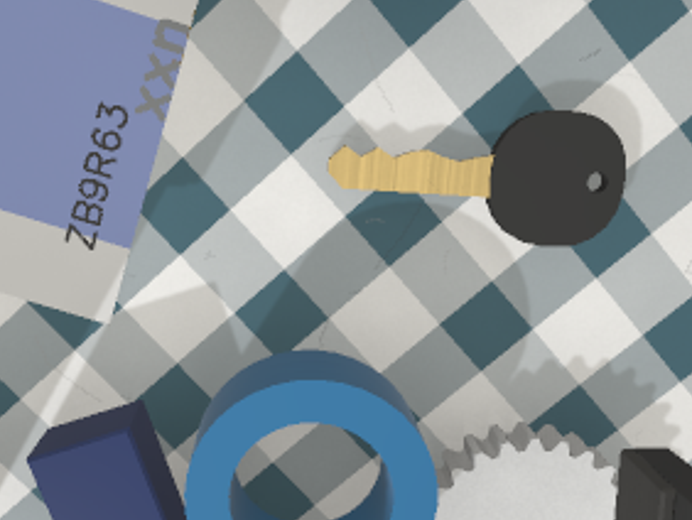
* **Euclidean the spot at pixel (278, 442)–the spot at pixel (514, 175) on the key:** 7.4 centimeters
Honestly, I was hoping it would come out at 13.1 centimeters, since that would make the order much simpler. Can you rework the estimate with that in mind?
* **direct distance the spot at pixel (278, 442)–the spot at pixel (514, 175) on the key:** 7.4 centimeters
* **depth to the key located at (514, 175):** 15.7 centimeters
